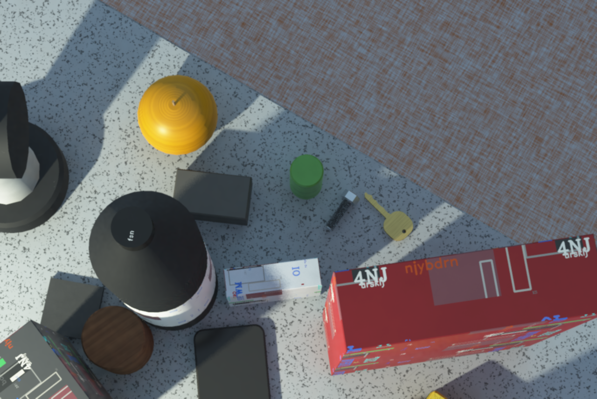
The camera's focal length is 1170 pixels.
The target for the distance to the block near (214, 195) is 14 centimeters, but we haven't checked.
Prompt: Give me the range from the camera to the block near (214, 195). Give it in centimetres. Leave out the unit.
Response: 112.8

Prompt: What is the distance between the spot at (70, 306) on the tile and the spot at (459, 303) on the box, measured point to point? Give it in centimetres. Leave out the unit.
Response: 44.1

